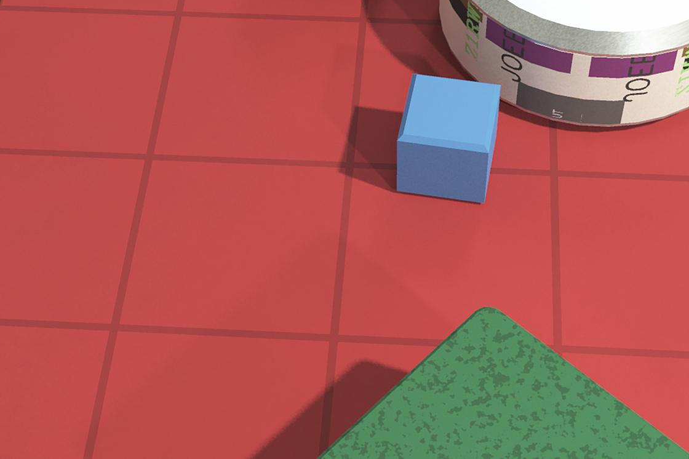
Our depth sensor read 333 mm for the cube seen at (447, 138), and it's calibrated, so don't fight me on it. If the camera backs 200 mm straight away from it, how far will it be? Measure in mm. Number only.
533
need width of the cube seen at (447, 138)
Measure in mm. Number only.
23
